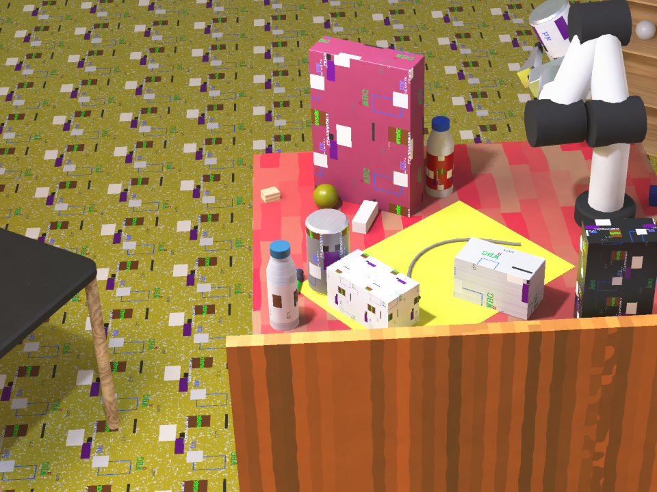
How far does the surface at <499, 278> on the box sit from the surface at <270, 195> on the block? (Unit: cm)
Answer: About 48 centimetres.
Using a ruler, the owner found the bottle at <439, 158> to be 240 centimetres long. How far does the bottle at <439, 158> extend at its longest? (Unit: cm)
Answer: Roughly 14 centimetres. The 240 centimetres figure must have the wrong number or unit.
